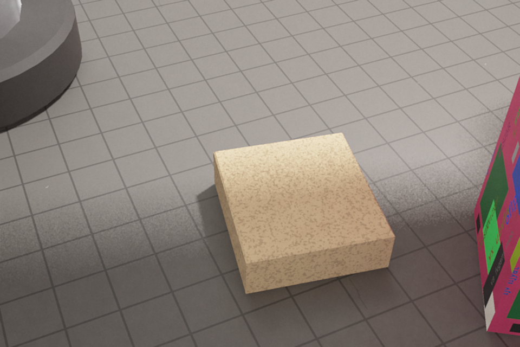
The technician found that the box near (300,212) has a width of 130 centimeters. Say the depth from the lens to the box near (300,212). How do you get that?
130 centimeters can't be right, so I'll go by the picture.
Actual span: about 6.9 cm
Edge pixels: (226, 223), (374, 195)
Span in pixels = sqrt((374 - 226)^2 + (223 - 195)^2) = 151 px
Focal length: about 680 px
Distance from the camera = focal length * actual span / span in pixels = 680 * 6.9 / 151 = 31.1 cm
